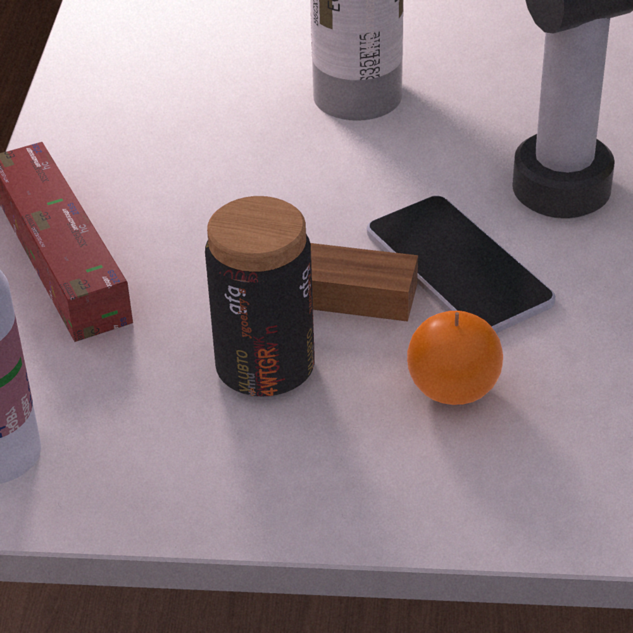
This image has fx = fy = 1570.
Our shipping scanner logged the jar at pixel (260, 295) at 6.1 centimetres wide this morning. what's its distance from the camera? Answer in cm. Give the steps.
True size = 6.1 cm (from the question)
Edge pixels: (209, 298), (312, 293)
Size in pixels = sqrt((312 - 209)**2 + (298 - 293)**2) = 103 px
Distance from the camera = focal length * true size / size in pixels = 1570 * 6.1 / 103 = 93.0 cm
